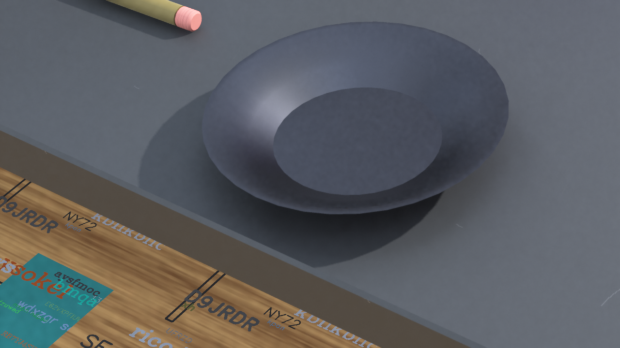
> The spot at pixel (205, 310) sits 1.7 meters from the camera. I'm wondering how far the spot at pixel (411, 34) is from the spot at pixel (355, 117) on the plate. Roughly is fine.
0.05 meters
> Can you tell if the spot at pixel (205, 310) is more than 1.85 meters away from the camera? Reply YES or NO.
NO
